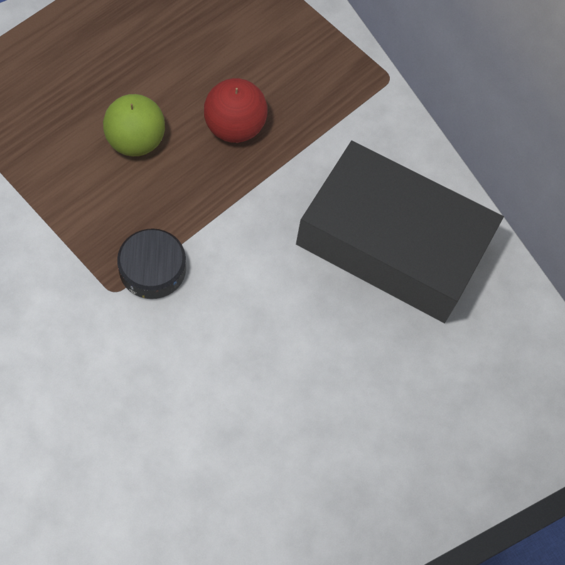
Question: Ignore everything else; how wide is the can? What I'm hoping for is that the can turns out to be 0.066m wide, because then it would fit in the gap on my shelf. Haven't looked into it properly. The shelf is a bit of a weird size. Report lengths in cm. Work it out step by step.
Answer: Depth ≈ 119.2 cm
Endpoints: (117, 263), (185, 263)
Size in the image = 185 - 117 = 68 px
Focal length ≈ 970 px
Actual size = depth · size in the image / focal length = 119.2 · 68 / 970 = 8.4 cm
